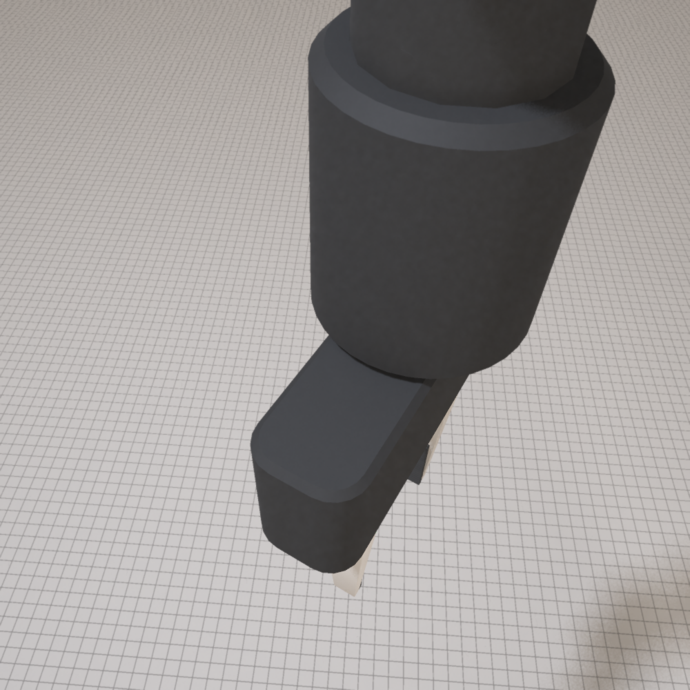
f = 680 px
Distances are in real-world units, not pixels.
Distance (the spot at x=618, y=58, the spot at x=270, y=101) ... 139.9 centimetres
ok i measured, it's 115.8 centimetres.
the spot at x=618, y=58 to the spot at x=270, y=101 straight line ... 115.8 centimetres
